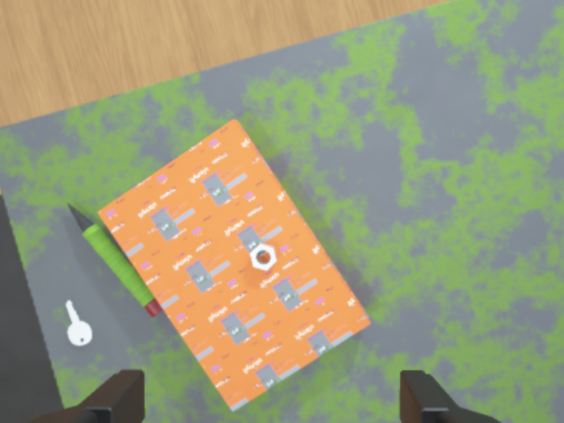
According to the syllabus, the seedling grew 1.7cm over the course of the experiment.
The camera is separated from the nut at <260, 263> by 38.1cm.
